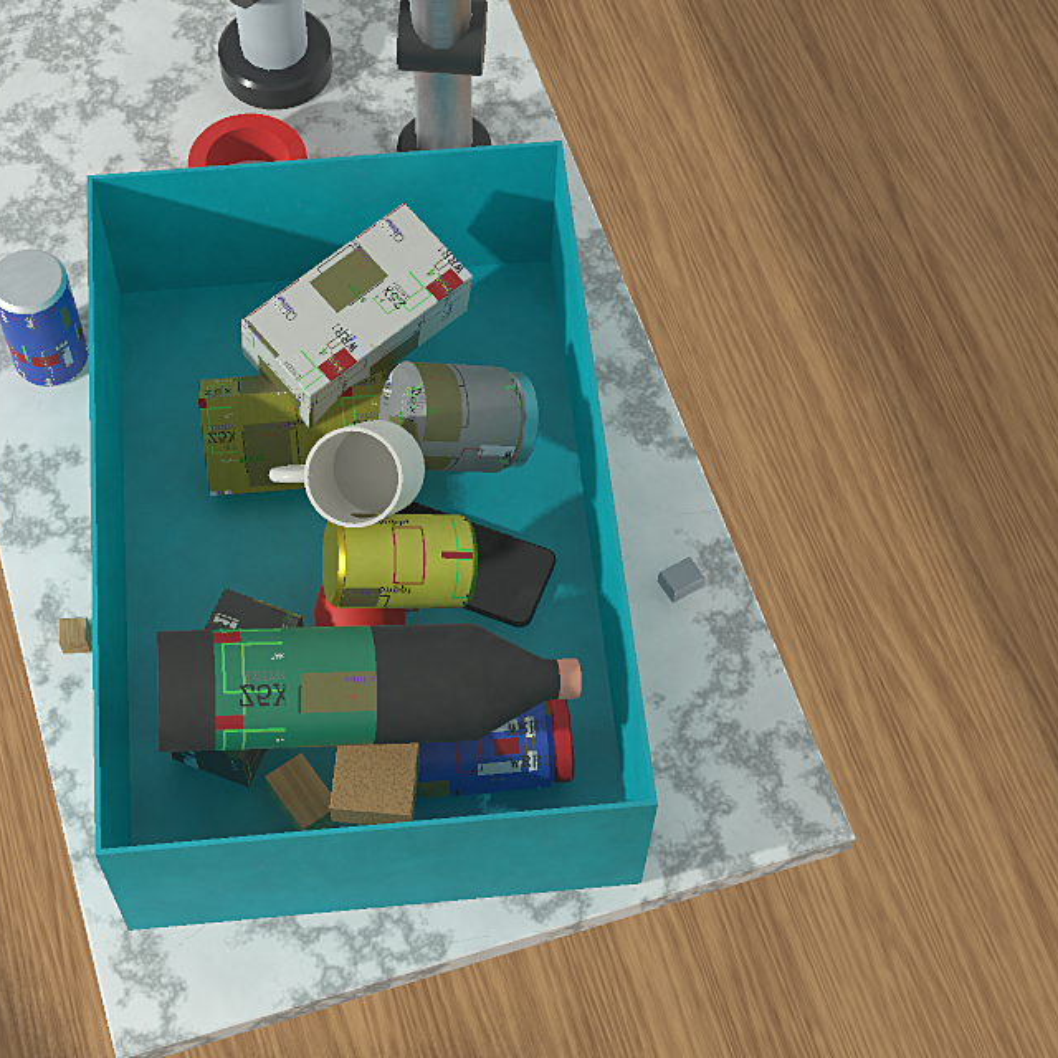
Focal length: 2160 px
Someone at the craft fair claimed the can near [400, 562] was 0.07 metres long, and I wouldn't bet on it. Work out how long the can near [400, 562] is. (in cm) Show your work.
Depth: about 167.4 cm
Edges: (323, 561), (476, 561)
Apparent size = 476 - 323 = 153 px
Actual size = depth * apparent size / focal length = 167.4 * 153 / 2160 = 11.9 cm
